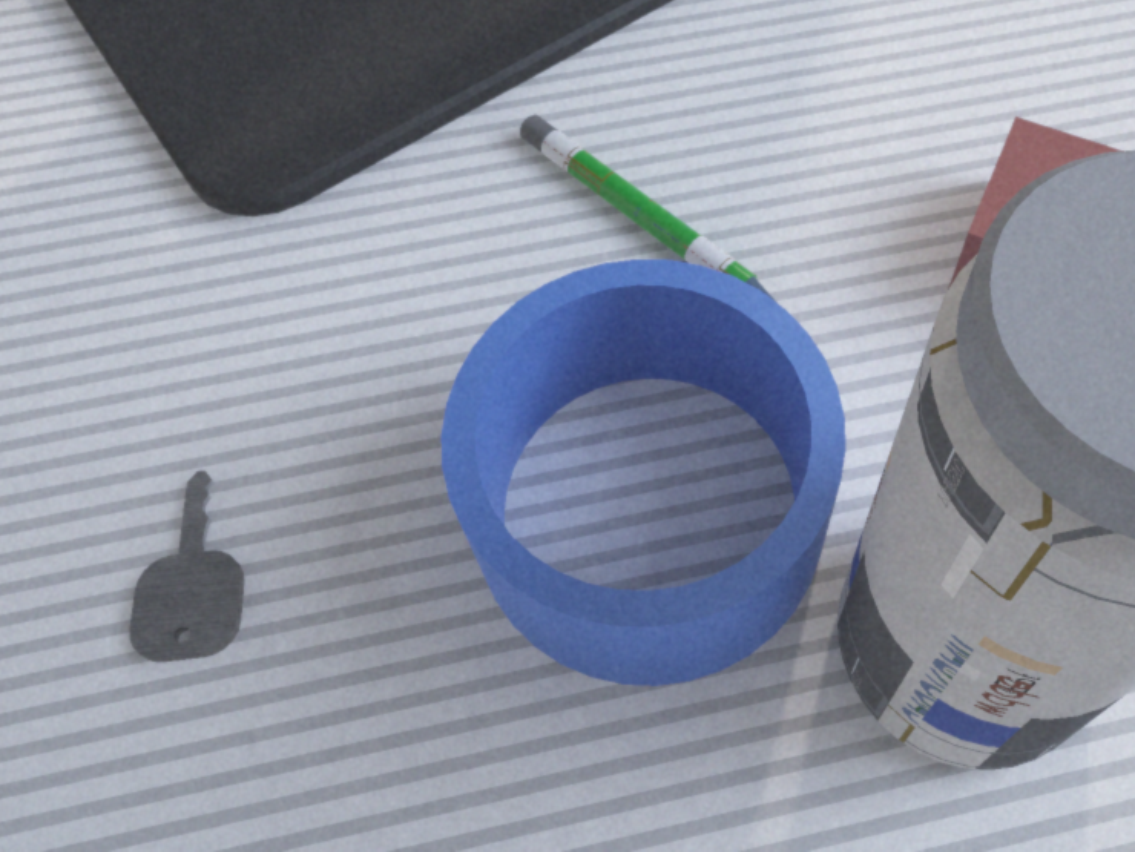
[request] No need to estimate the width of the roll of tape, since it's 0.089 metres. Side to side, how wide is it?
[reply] 0.089 metres.
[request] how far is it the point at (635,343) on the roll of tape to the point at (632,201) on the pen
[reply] 0.057 metres.
